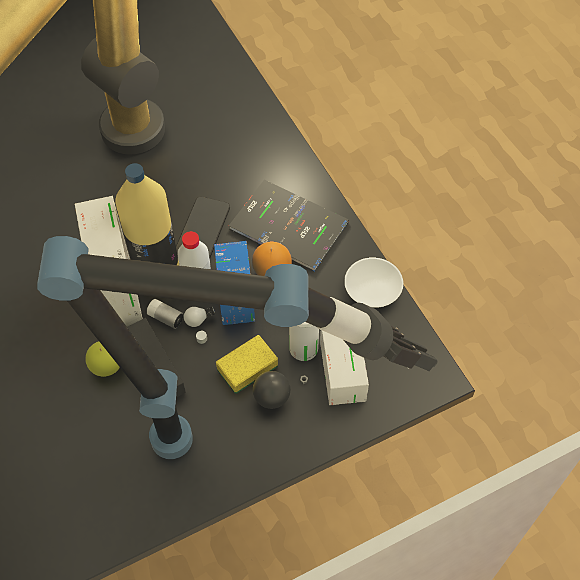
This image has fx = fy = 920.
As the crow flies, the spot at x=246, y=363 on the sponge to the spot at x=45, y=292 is 58 cm.
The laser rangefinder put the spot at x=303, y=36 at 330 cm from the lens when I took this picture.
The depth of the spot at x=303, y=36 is 330 cm.
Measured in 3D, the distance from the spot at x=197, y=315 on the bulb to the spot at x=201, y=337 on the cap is 4 cm.
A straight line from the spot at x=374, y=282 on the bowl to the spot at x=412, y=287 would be 97 cm long.
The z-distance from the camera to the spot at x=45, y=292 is 114 cm.
